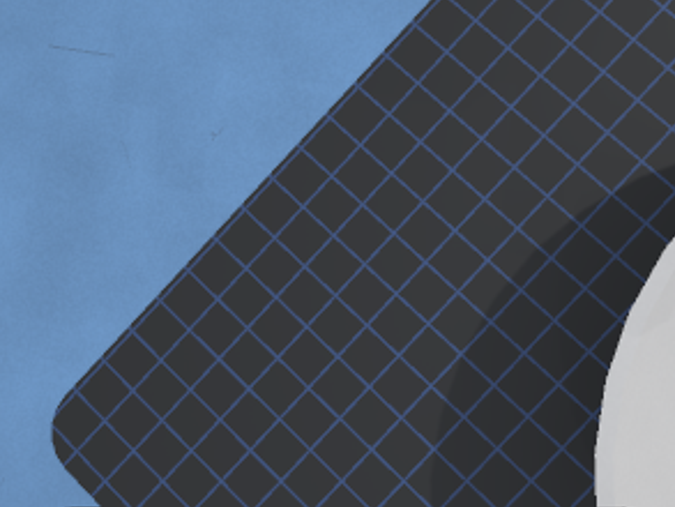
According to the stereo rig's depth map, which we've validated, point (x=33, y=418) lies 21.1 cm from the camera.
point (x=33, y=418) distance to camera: 21.1 cm
